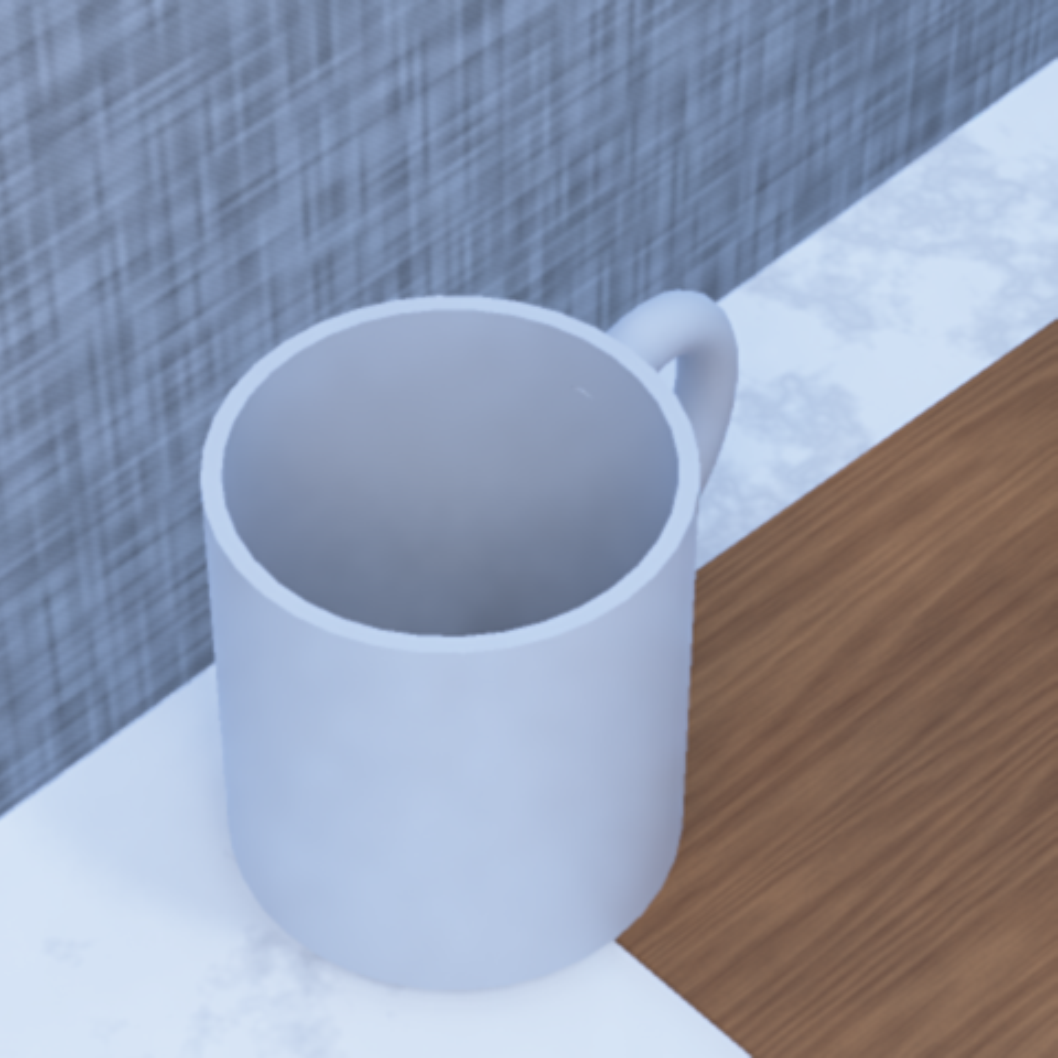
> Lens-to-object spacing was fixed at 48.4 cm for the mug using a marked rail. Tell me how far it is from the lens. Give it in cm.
48.4 centimeters
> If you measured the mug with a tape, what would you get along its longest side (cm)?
about 8.1 centimeters
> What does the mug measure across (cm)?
about 5.4 centimeters
